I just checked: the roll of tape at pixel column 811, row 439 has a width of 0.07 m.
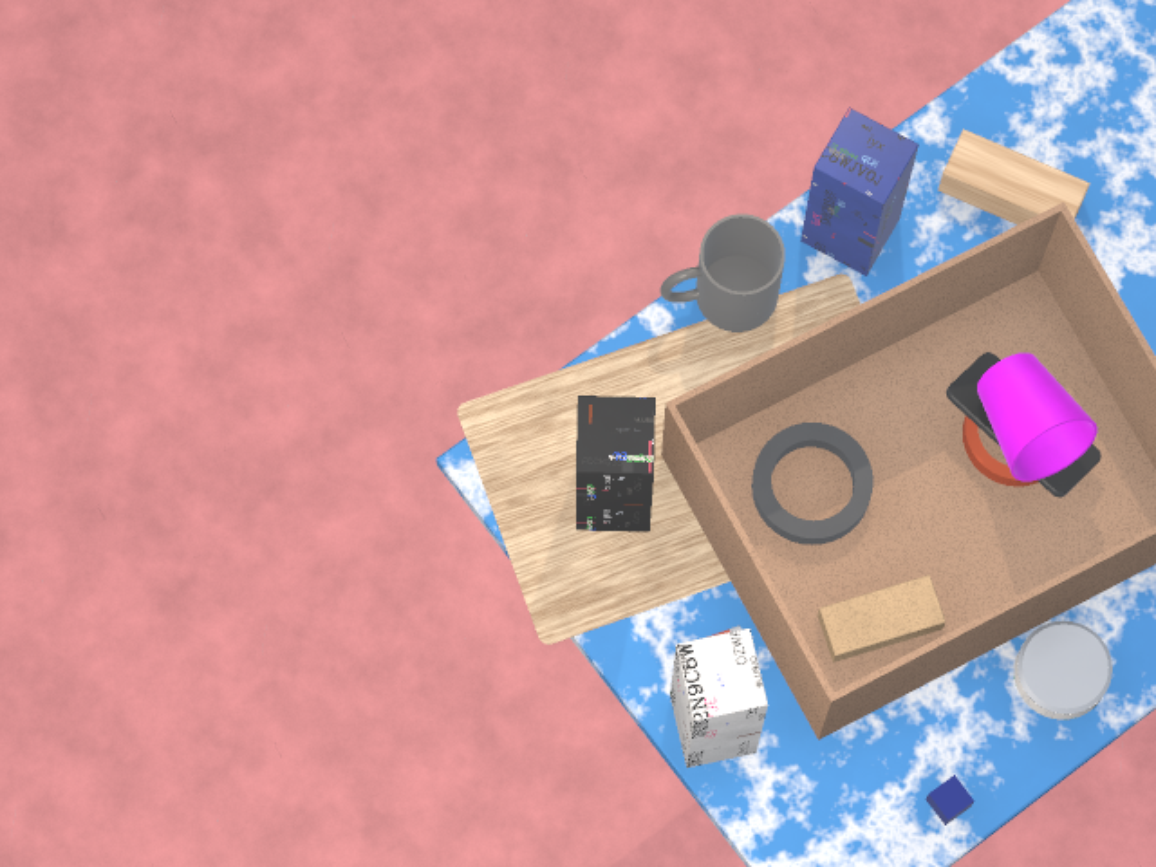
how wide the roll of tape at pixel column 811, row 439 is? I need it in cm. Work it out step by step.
True span ≈ 7.0 cm, as given
There's nothing to calculate: the width is 7.0 cm.
